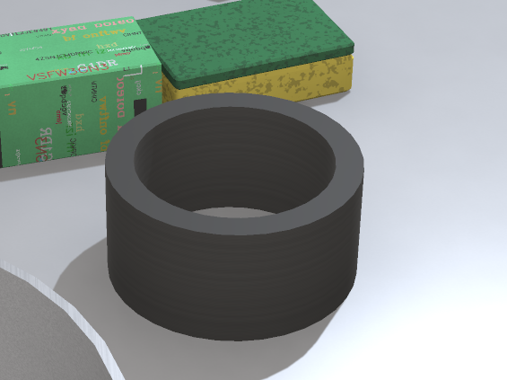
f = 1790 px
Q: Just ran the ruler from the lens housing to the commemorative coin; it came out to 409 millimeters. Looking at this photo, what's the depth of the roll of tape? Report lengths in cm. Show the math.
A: Actual size ≈ 9.5 cm
Edges: (106, 216), (360, 216)
Size in pixels = 360 - 106 = 254 px
Distance from the camera = focal length * actual size / size in pixels = 1790 * 9.5 / 254 = 66.9 cm
